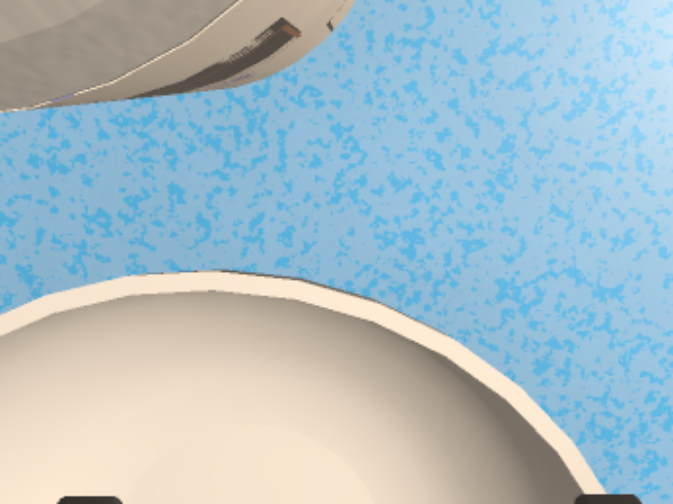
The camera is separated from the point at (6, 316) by 0.123 meters.
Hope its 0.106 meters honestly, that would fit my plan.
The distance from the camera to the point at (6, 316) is 0.123 meters.
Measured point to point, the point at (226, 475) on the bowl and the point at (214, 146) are 0.072 meters apart.
